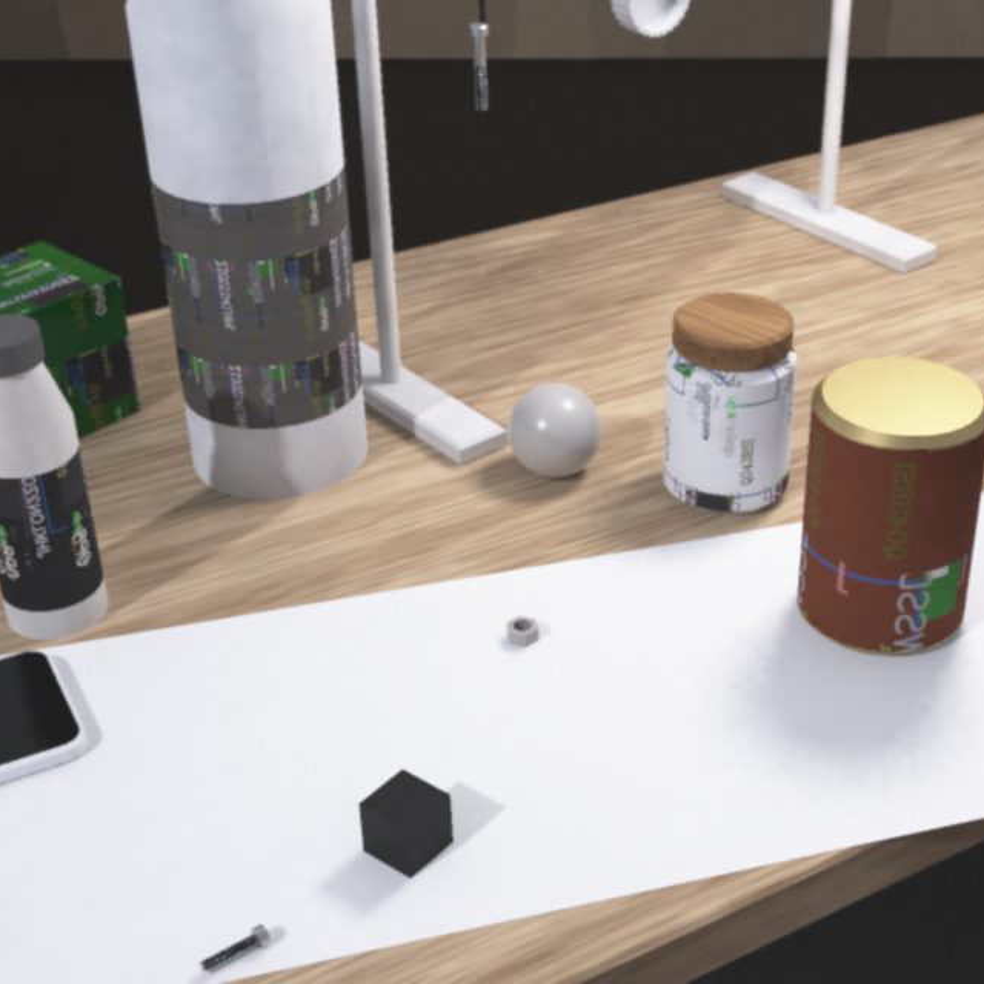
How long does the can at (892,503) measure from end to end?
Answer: 0.126m
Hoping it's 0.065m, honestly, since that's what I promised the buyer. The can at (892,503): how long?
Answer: 0.126m
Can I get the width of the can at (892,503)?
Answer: 0.071m
